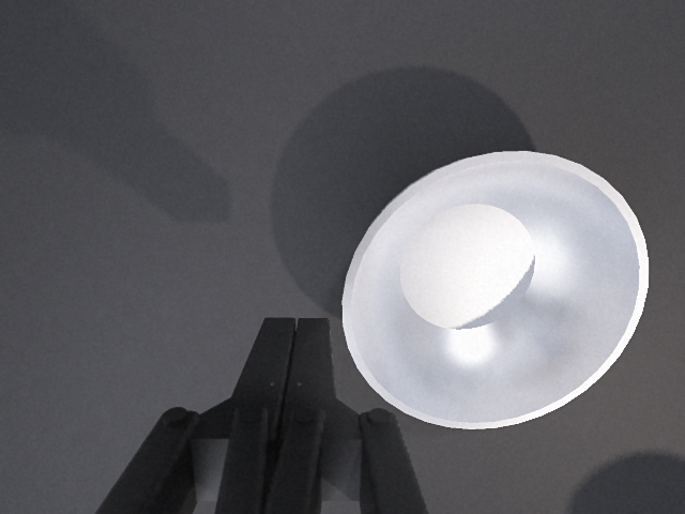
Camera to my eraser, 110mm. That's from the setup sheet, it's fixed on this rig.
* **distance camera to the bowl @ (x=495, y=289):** 193mm.
